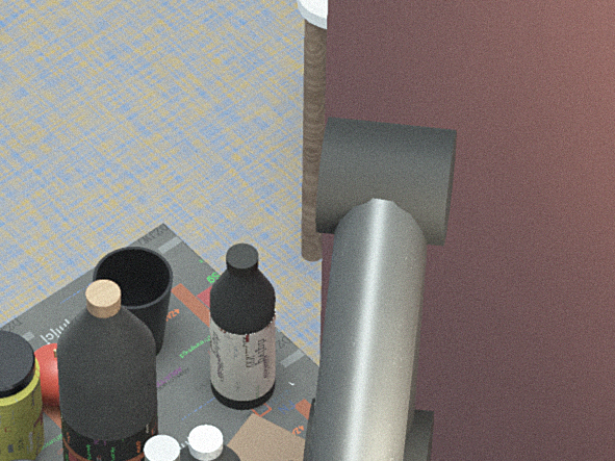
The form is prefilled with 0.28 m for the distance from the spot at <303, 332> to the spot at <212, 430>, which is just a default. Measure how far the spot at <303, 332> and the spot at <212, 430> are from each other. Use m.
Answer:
1.23
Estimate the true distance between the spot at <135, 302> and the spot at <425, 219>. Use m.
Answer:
0.56
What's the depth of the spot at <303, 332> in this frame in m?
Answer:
4.61
